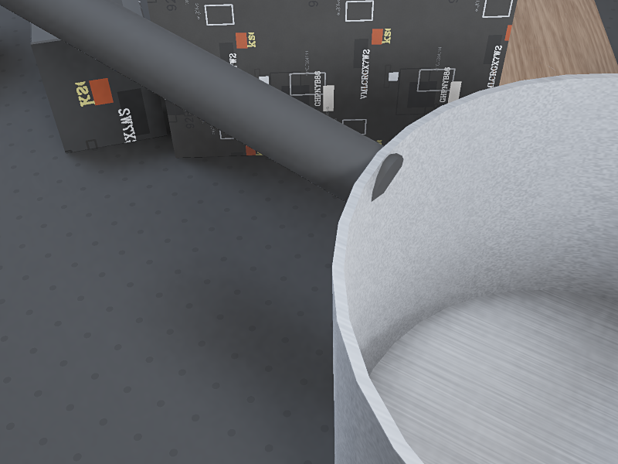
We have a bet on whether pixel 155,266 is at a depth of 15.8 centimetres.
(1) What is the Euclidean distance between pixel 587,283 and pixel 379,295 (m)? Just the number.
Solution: 0.115
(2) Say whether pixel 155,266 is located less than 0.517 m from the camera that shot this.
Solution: Yep
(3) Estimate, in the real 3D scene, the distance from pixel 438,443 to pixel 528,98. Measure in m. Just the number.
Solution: 0.134
